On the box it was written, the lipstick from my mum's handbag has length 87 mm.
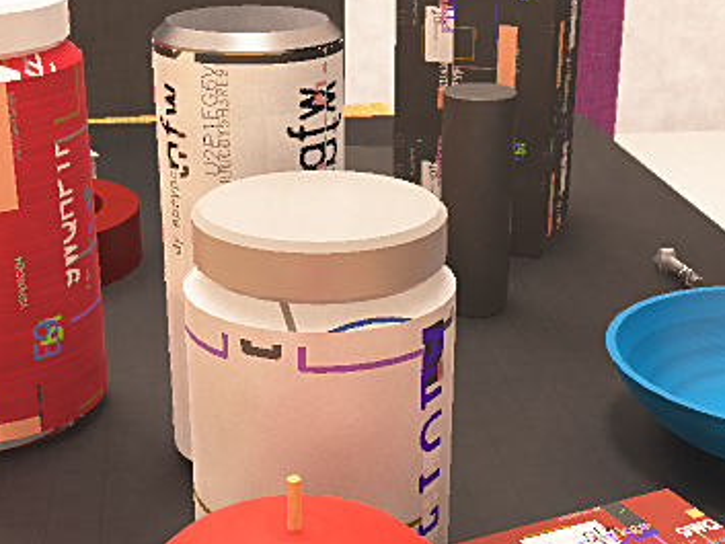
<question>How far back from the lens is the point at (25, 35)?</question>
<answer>387 mm.</answer>
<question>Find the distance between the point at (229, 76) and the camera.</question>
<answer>356 mm.</answer>
